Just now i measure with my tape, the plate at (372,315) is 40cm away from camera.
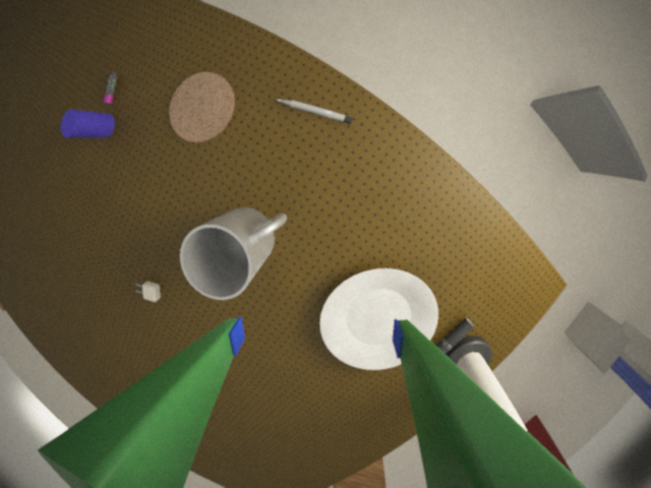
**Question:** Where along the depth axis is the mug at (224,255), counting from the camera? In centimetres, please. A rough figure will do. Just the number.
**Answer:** 38

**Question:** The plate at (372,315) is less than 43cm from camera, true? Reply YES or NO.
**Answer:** YES

